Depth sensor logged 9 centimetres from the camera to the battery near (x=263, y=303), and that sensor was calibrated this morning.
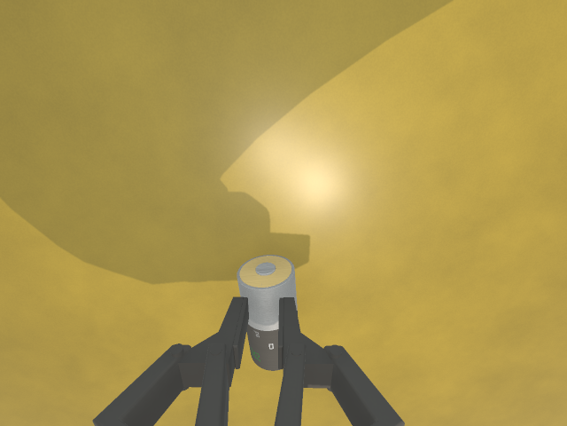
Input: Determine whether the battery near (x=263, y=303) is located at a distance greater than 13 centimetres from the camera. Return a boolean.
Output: False
